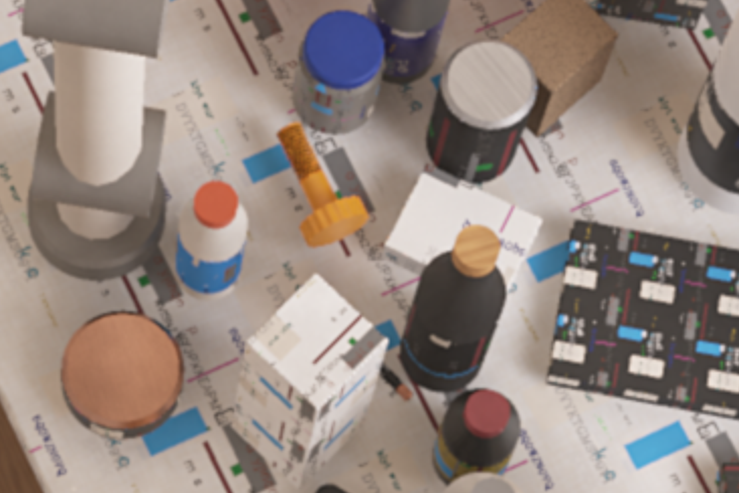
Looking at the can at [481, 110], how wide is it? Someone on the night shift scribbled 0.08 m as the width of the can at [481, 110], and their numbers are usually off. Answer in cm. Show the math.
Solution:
Depth ≈ 255.9 cm
Edge pixels: (437, 96), (523, 125)
Size in pixels = √((523 − 437)² + (125 − 96)²) = 91 px
Focal length ≈ 3730 px
Actual size = depth × size in pixels ÷ focal length = 255.9 × 91 ÷ 3730 = 6.2 cm
